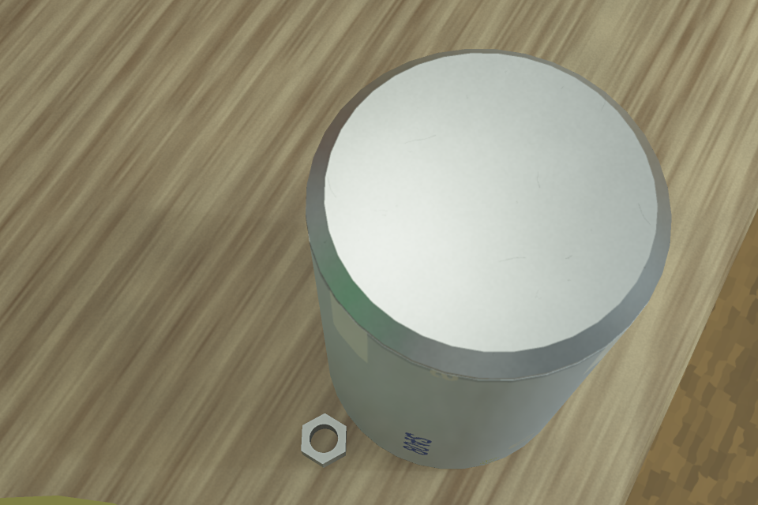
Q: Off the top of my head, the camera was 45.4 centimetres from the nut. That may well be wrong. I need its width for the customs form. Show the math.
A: Distance from the camera: about 26.3 cm
Opposite edges: (301, 439), (345, 441)
Span in the image = sqrt((345 - 301)^2 + (441 - 439)^2) = 44 px
Focal length: about 900 px
Physical span = distance from the camera * span in the image / focal length = 26.3 * 44 / 900 = 1.3 cm
